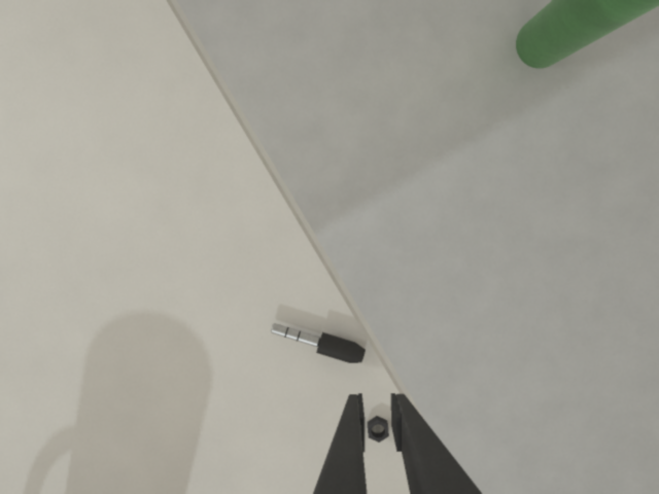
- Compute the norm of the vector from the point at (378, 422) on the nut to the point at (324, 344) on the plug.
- ~0.06 m
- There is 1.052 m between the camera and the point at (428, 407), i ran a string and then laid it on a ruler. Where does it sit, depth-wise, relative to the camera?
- Using the given value, 1.052 m.
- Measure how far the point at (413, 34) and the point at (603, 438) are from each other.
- Straight line: 0.805 m.
